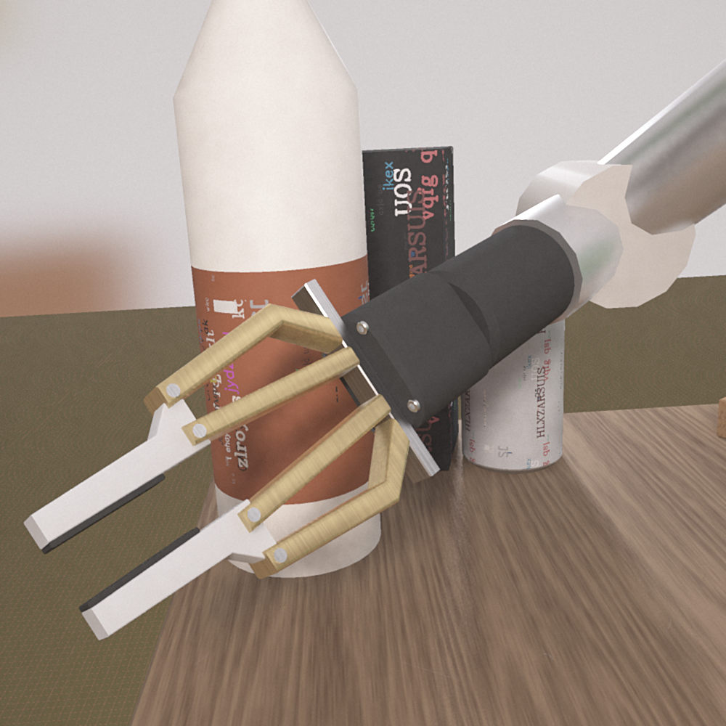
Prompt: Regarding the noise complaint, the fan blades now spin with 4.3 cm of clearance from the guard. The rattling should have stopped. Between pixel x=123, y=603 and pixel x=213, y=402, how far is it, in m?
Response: Around 0.182 m

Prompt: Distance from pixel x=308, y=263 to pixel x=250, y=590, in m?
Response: Around 0.163 m

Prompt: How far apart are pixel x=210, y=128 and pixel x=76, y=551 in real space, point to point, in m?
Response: Around 1.843 m

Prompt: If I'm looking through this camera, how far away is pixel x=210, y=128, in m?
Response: Around 0.352 m

